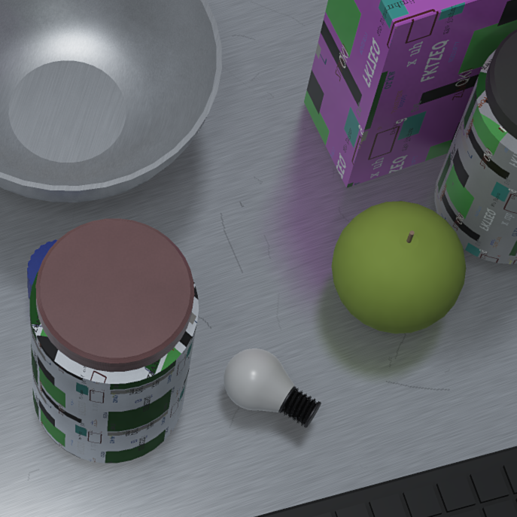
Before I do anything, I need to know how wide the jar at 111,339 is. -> 79 mm
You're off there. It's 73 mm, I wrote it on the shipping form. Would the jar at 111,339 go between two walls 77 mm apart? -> yep
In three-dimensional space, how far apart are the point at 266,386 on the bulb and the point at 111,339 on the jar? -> 133 mm
